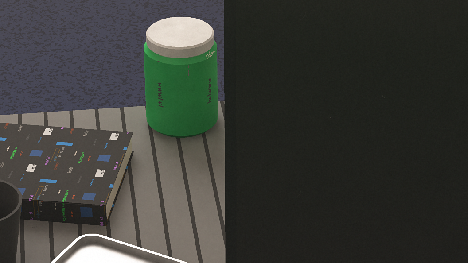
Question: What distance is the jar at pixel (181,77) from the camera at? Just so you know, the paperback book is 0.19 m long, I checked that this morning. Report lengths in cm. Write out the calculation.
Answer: True span ≈ 8.4 cm
Opposite edges: (145, 77), (217, 76)
Apparent span = √((217 - 145)² + (77 - 76)²) = 72 px
Focal length ≈ 1520 px
Distance = focal length · true span / apparent span = 1520 · 8.4 / 72 = 177.3 cm
